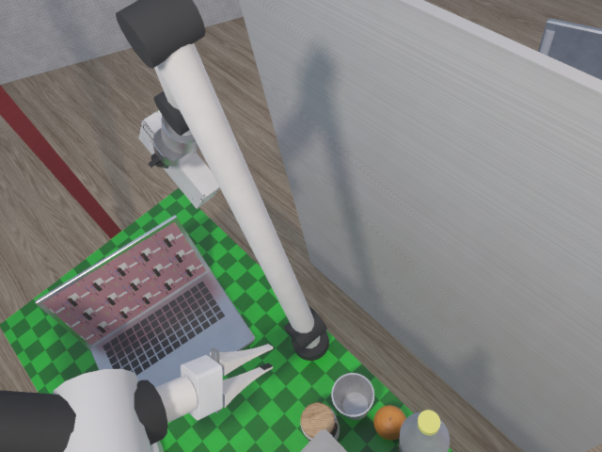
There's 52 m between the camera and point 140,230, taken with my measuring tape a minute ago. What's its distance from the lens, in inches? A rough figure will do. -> It looks closer to 52 inches, so I'd double-check that 52 m.
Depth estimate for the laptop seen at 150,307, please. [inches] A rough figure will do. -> Maybe 46 inches.
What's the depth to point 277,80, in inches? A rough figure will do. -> I'd say 51 inches.
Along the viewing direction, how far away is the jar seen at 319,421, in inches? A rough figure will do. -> It's 36 inches away.
